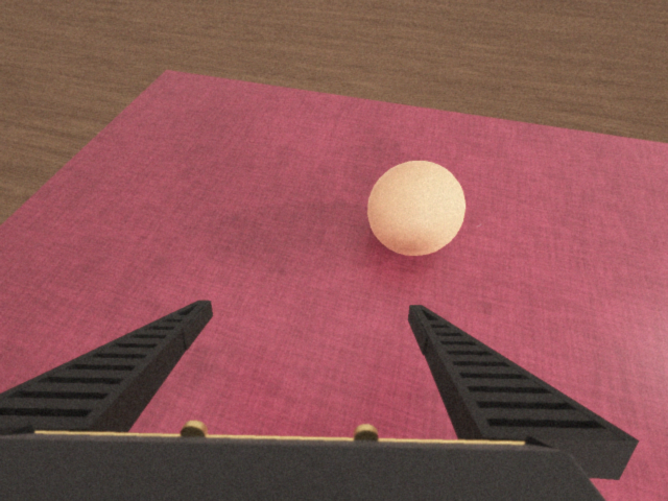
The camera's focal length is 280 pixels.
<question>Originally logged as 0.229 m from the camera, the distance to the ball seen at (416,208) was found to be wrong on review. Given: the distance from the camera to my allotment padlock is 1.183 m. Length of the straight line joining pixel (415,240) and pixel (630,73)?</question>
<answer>roughly 2.538 m</answer>
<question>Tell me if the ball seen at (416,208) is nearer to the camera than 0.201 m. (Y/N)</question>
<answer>Y.</answer>
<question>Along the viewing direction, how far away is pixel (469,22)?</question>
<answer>Roughly 2.073 m from the viewpoint.</answer>
